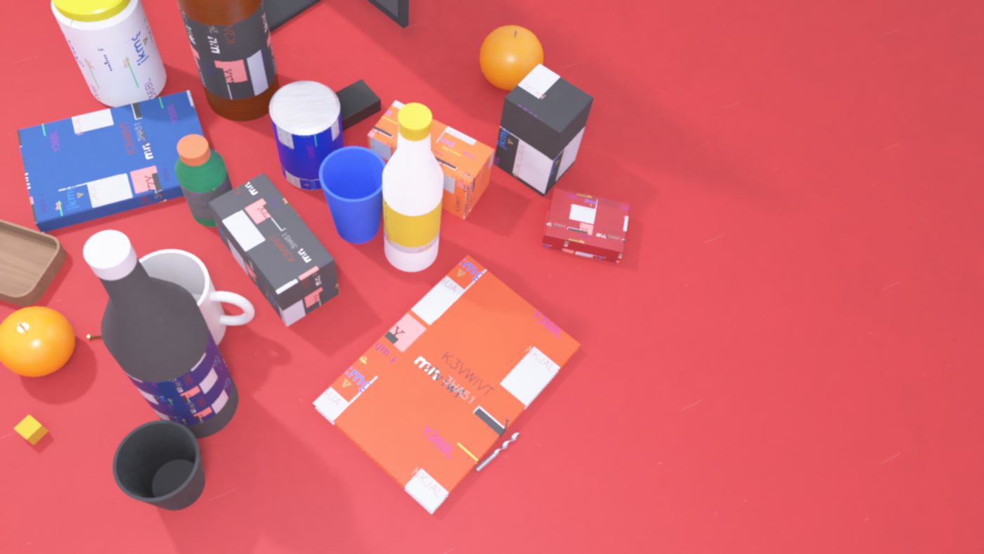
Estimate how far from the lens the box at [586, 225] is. 94 cm.
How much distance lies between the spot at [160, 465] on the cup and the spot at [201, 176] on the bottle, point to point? 29 cm.
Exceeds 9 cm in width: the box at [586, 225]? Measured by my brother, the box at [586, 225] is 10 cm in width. Yes.
